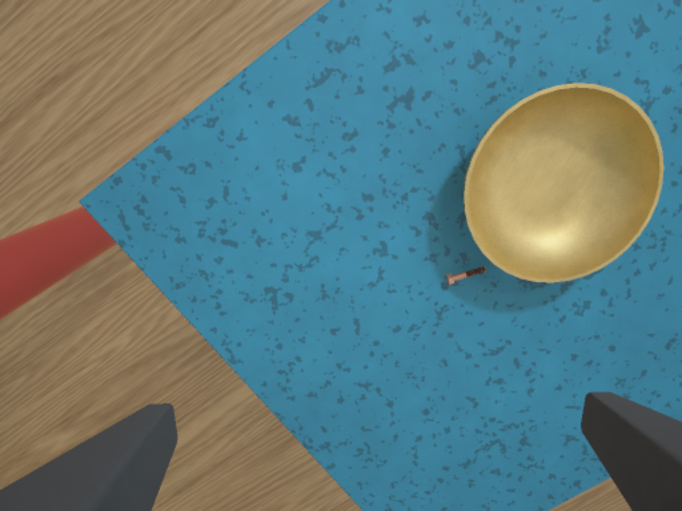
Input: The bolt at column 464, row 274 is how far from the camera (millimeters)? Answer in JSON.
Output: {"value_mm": 410}
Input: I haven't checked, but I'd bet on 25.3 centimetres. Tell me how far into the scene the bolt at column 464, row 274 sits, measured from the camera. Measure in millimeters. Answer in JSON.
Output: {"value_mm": 410}
